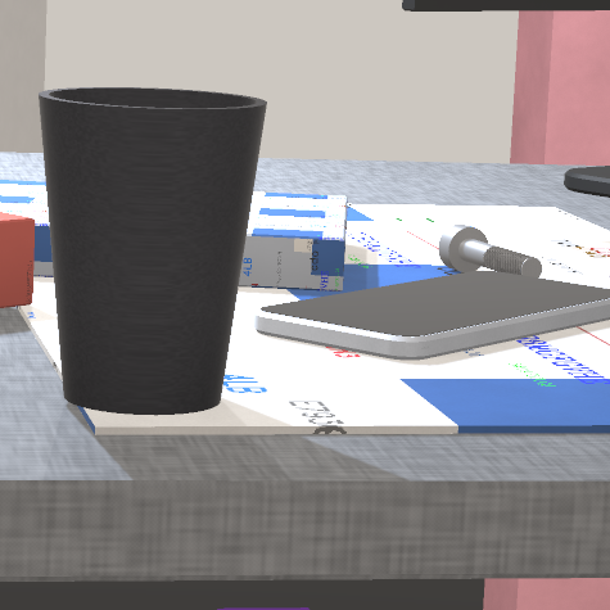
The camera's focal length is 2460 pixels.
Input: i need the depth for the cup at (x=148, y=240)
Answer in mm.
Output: Depth: 707 mm.
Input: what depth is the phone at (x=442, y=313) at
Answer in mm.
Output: Looks like 868 mm.
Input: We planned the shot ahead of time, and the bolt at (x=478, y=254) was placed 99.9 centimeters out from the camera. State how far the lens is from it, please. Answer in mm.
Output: It's 999 mm, as stated.
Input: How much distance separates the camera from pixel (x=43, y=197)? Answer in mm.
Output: Depth: 1032 mm.
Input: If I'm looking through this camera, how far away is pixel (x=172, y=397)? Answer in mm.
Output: That's 722 mm.
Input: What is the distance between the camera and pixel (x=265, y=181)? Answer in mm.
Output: 1313 mm from the camera.
